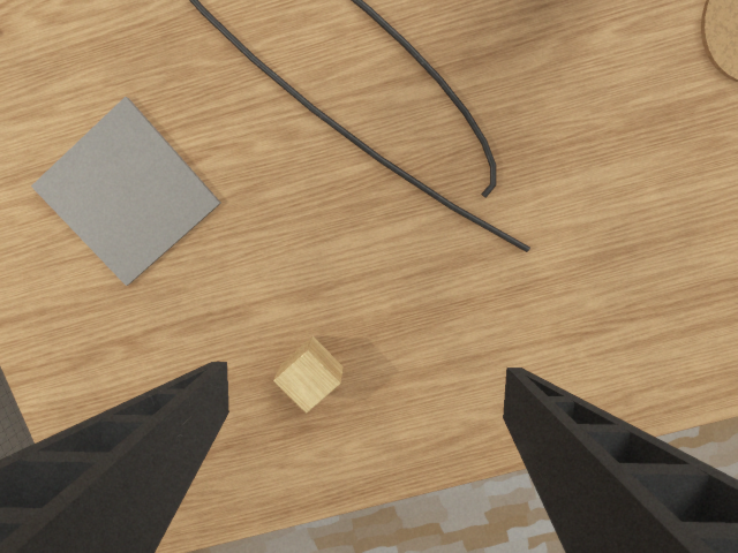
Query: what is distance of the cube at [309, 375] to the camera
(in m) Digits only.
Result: 0.36
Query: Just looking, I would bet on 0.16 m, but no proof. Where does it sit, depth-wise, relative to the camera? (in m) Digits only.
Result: 0.36
